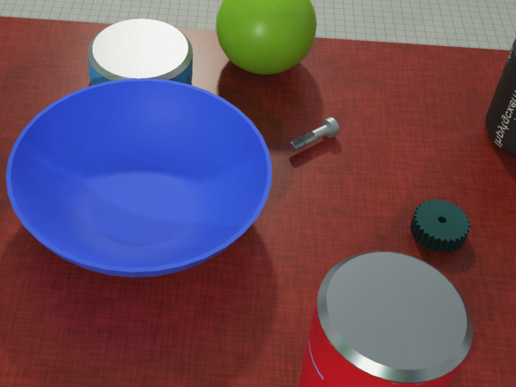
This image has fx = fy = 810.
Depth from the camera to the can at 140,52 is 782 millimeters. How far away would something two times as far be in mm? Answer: 1564 millimeters
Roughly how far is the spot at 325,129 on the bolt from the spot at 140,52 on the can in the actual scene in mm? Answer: 192 millimeters
